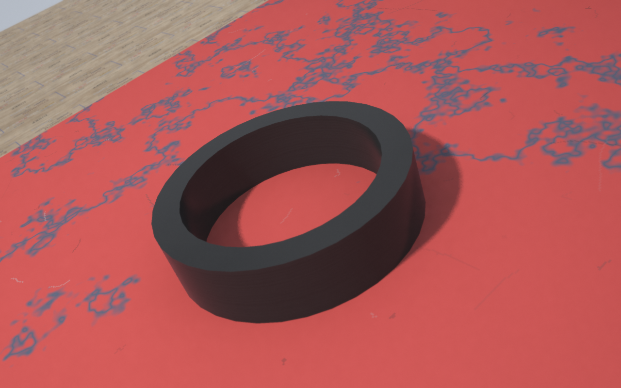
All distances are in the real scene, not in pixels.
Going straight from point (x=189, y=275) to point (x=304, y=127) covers 0.084 meters.
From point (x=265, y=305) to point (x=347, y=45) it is 0.202 meters.
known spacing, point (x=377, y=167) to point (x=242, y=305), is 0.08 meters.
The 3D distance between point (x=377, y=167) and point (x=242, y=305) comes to 0.08 meters.
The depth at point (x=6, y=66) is 3.397 meters.
